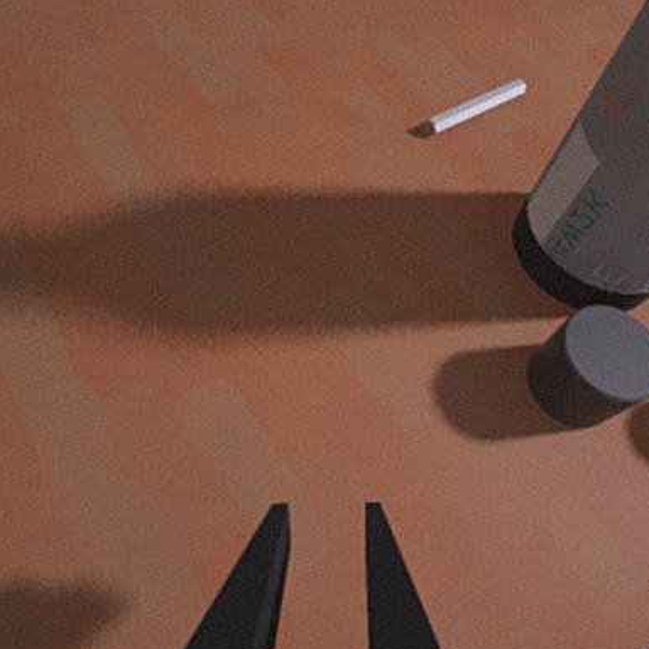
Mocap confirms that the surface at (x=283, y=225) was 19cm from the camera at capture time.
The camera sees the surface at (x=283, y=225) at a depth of 19cm.
